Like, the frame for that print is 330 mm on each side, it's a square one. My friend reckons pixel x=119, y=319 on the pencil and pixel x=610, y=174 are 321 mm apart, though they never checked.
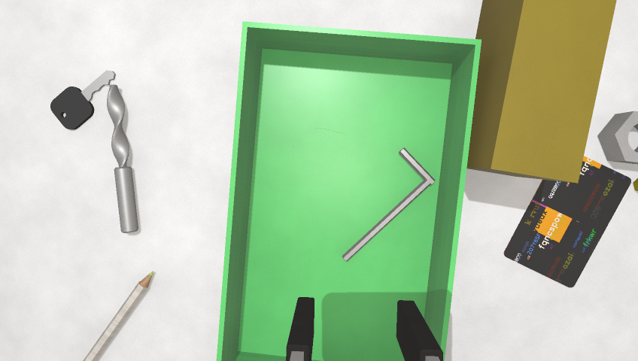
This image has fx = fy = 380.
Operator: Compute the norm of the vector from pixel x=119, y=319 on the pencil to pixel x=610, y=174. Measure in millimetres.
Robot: ~362 mm
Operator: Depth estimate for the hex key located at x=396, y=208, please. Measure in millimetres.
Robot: ~265 mm
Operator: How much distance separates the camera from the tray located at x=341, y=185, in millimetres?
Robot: ~271 mm
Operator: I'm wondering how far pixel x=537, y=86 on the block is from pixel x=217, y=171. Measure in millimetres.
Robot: ~206 mm
